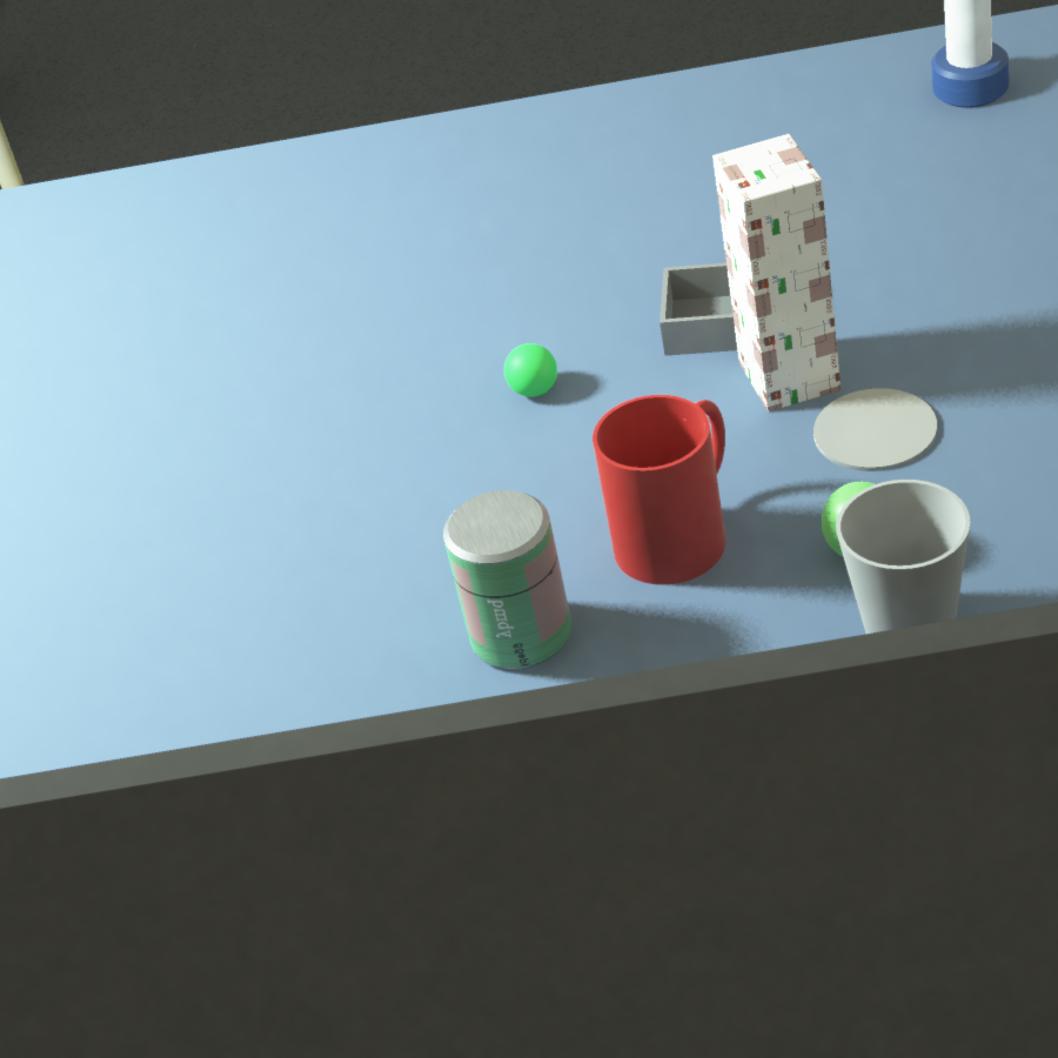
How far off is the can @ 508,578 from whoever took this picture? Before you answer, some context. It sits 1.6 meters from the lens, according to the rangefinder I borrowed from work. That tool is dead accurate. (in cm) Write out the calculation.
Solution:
Distance = 160.0 cm (from the question)
Answer: 160.0 cm
